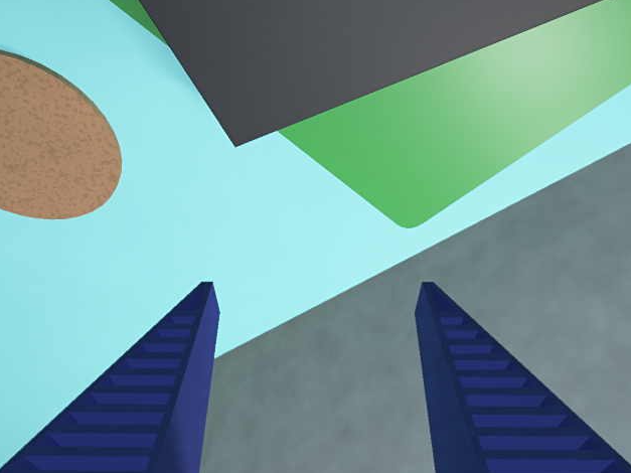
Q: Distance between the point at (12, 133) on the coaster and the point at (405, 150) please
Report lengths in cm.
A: ~20.4cm
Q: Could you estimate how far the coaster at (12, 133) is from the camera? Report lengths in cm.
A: ~23.4cm
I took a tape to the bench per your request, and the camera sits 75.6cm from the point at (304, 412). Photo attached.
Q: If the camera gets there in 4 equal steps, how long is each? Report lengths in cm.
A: 18.9cm
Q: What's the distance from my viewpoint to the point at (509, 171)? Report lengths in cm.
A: ~26.6cm
